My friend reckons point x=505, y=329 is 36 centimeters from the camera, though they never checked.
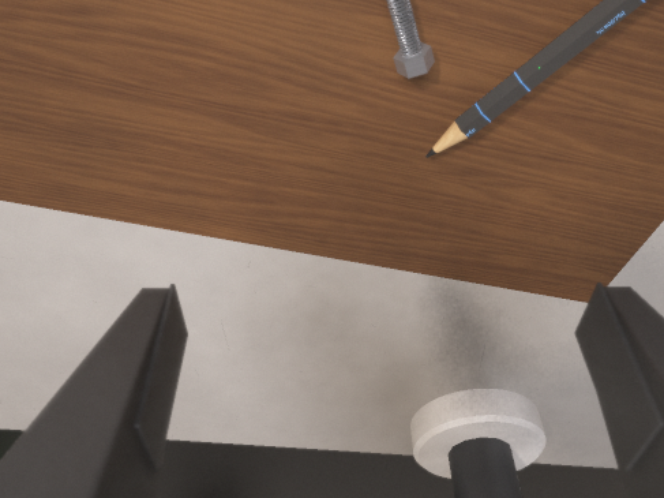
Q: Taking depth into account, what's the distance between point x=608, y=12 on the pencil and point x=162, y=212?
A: The distance is about 20.3 centimeters.
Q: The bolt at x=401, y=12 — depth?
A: I'd say 20.3 centimeters.
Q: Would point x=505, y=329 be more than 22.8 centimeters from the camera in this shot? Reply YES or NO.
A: YES.
